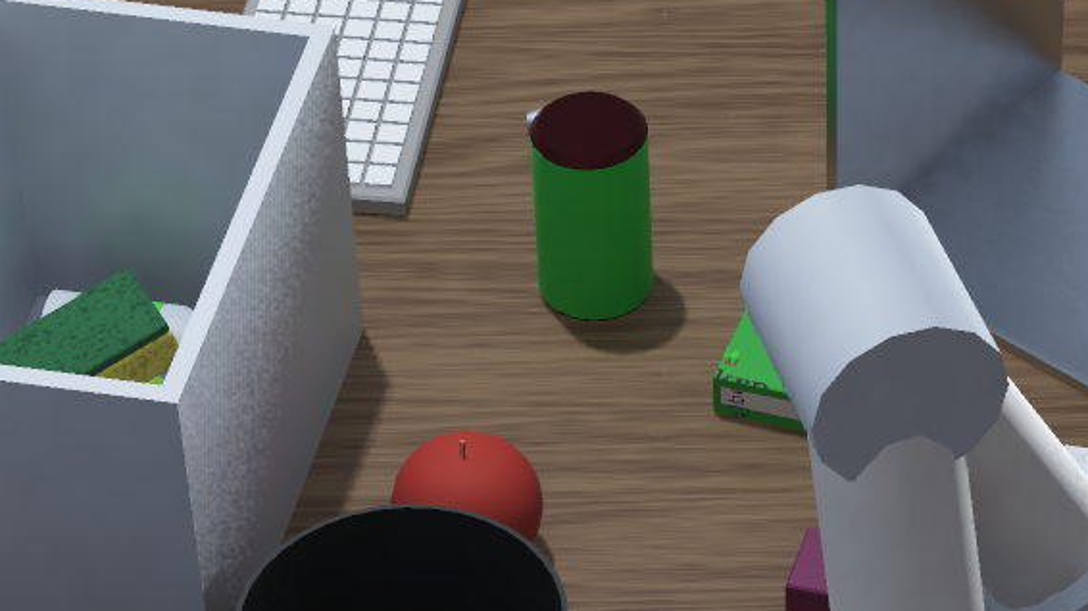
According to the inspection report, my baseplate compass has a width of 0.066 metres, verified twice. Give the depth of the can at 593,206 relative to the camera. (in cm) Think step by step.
Physical size ≈ 6.5 cm
Edges: (535, 208), (650, 204)
Apparent size = sqrt((650 - 535)^2 + (208 - 204)^2) = 115 px
Focal length ≈ 4660 px
Distance from the camera = focal length * physical size / apparent size = 4660 * 6.5 / 115 = 263.4 cm
